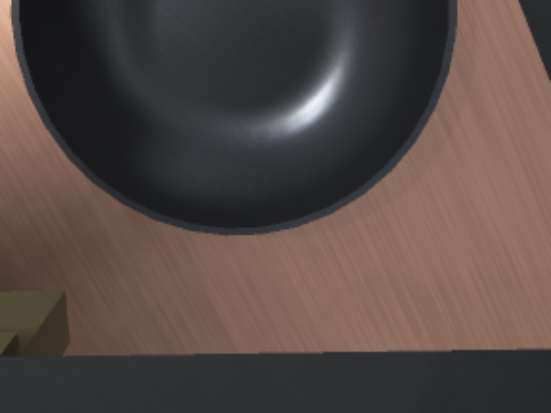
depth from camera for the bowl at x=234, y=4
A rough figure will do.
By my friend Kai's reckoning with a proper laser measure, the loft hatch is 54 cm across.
27 cm
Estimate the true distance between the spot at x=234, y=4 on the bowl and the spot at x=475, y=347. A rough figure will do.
19 cm
